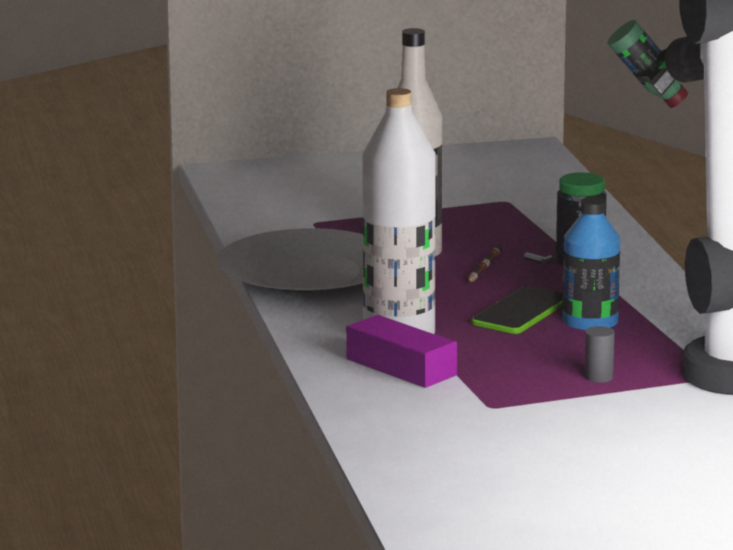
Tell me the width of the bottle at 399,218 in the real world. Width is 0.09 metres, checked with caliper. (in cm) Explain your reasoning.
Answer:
Actual size ≈ 9.0 cm (given)
There's nothing to calculate: the width is 9.0 cm.
